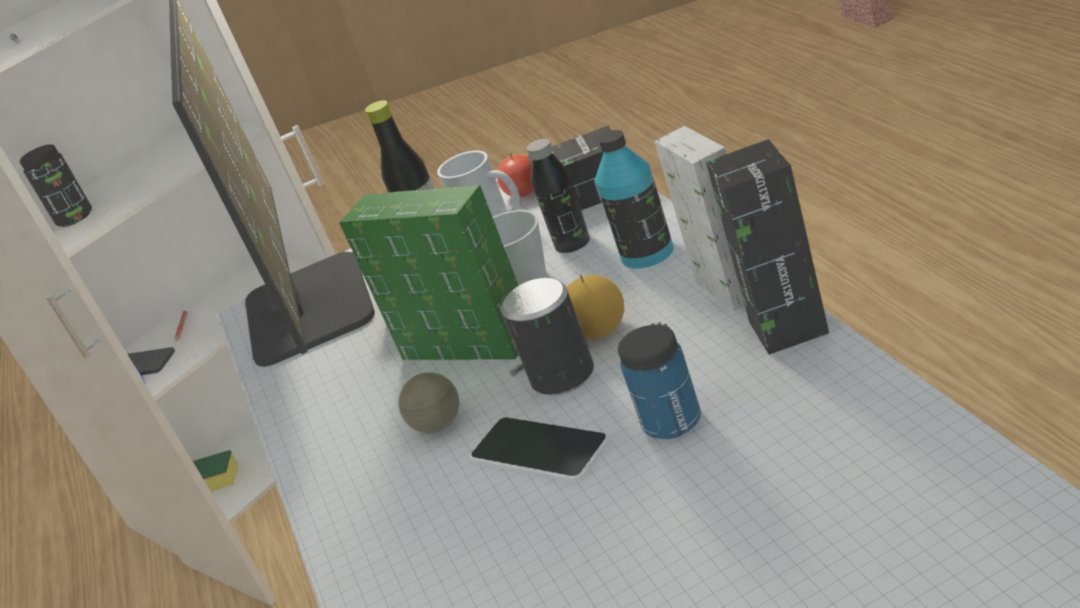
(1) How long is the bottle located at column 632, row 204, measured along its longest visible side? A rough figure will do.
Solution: I'd put the bottle located at column 632, row 204 at 0.17 meters.
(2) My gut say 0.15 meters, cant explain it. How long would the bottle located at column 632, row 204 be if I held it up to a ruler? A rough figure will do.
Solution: My estimate is 0.17 meters.
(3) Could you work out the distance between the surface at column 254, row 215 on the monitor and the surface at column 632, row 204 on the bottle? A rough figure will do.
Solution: They're about 0.45 meters apart.
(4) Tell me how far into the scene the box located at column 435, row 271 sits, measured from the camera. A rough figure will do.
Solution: 1.37 meters.
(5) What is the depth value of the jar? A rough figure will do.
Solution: Somewhere near 1.16 meters.
